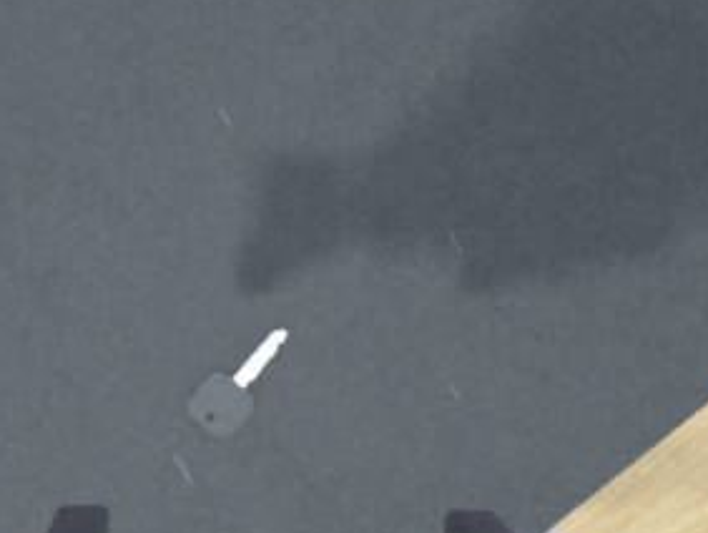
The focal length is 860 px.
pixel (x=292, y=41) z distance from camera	39 centimeters
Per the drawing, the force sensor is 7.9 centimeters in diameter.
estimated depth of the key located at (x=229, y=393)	39 centimeters
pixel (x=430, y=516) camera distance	41 centimeters
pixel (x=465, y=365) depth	41 centimeters
